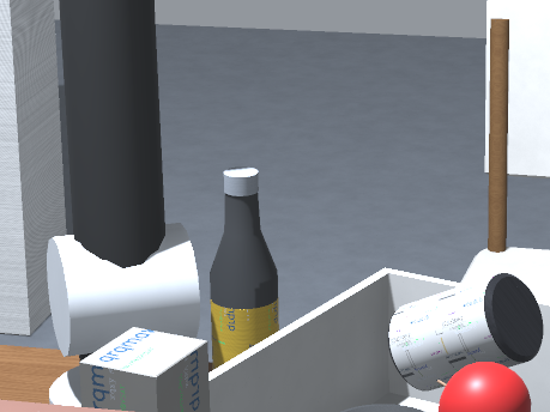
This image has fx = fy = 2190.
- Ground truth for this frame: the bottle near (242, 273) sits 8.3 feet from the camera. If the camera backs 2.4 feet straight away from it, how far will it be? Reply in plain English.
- That comes to 10.7 feet.
